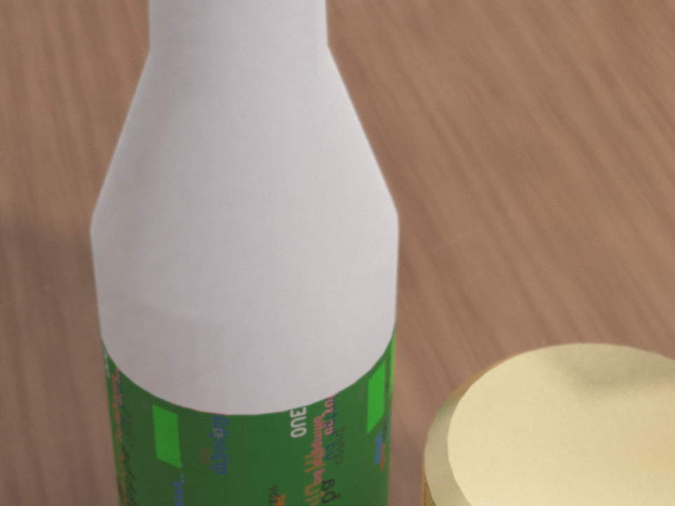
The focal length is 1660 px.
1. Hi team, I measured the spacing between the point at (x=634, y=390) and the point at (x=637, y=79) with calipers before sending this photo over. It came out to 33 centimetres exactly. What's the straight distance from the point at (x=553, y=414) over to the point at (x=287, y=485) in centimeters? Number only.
6
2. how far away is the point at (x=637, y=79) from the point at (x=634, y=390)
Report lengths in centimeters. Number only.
33
